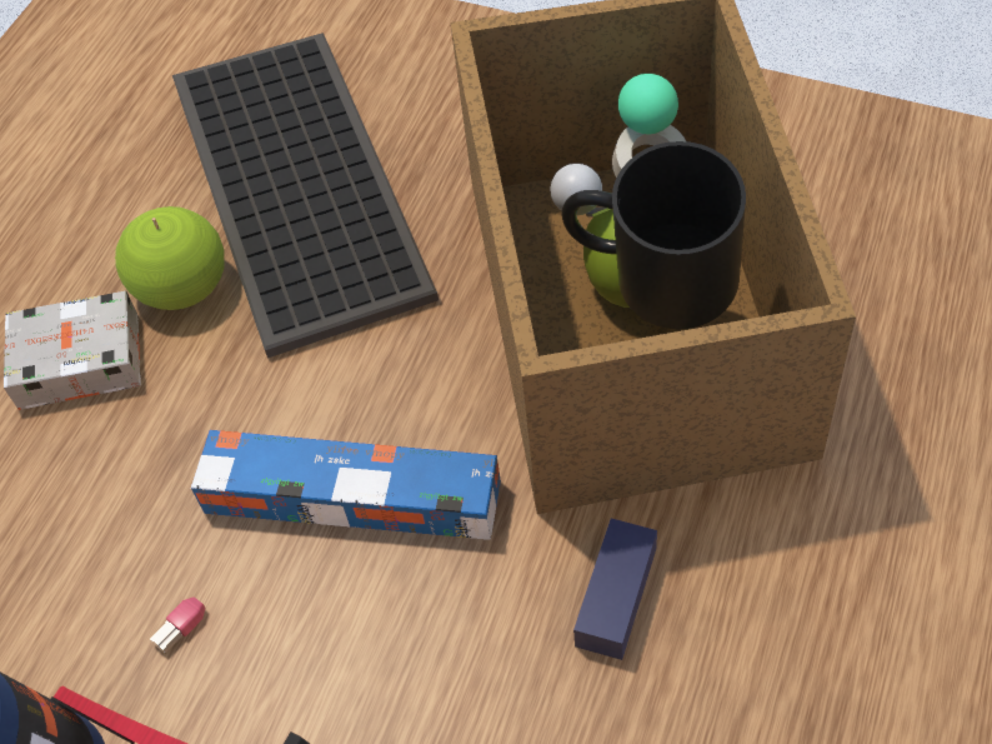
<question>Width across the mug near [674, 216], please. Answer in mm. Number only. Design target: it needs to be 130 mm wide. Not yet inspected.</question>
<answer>101</answer>
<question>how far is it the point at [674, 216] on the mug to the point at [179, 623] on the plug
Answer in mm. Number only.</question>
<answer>416</answer>
